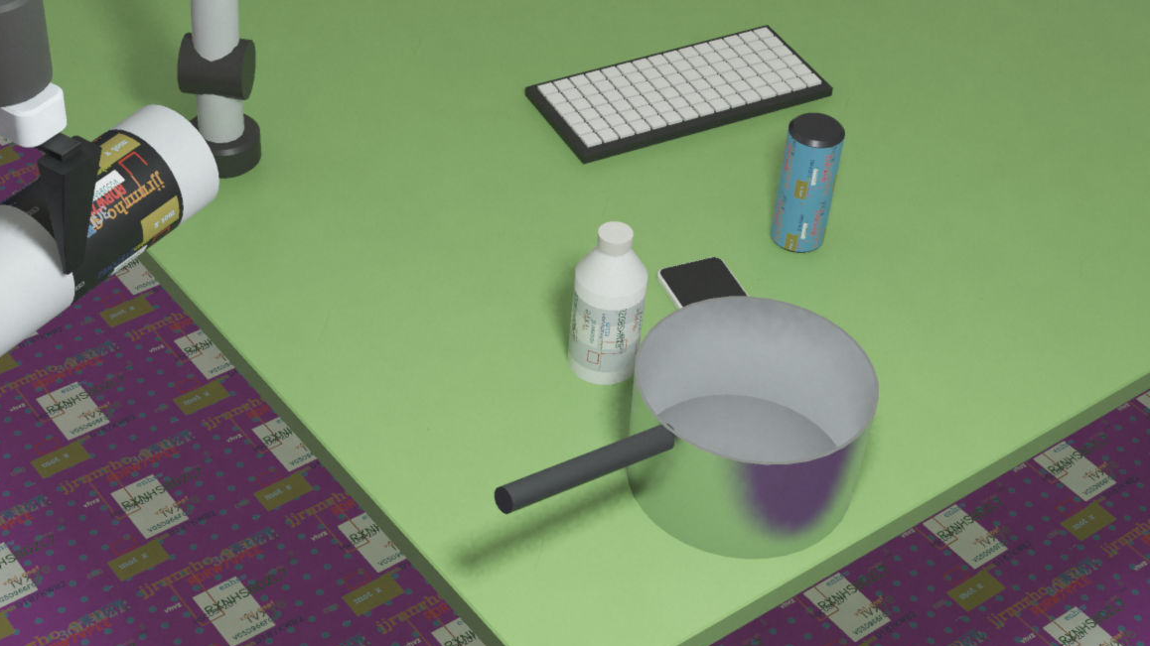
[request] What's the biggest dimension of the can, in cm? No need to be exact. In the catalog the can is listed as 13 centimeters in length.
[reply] 13
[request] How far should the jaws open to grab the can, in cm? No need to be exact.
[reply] 5
